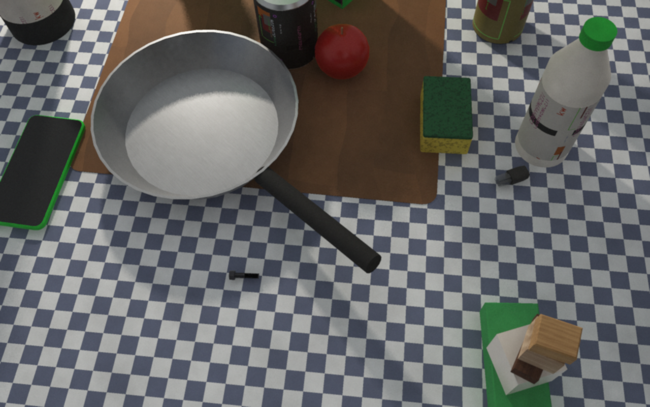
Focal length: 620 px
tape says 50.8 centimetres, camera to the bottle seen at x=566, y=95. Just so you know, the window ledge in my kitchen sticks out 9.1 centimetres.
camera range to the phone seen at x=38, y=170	60.5 centimetres.
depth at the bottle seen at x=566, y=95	50.8 centimetres.
